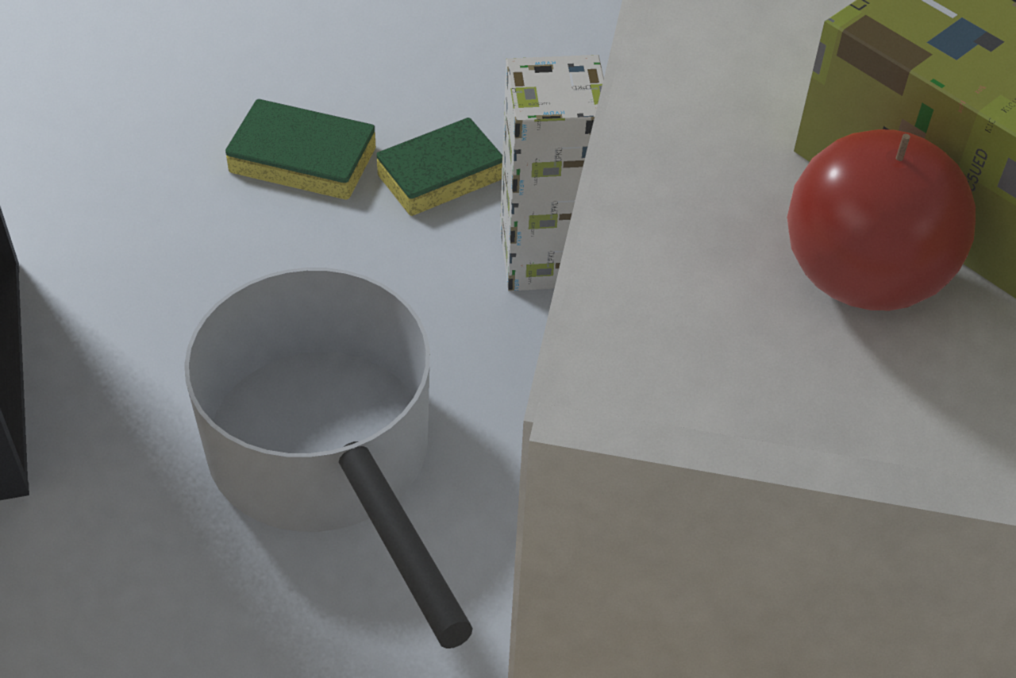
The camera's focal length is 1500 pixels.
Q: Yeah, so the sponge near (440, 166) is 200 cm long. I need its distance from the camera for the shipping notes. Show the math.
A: 200 cm can't be right, so I'll go by the picture.
Physical size ≈ 9.8 cm
Endpoints: (388, 186), (493, 144)
Size in pixels = √((493 - 388)² + (186 - 144)²) = 113 px
Depth = focal length × physical size / size in pixels = 1500 × 9.8 / 113 = 130.1 cm
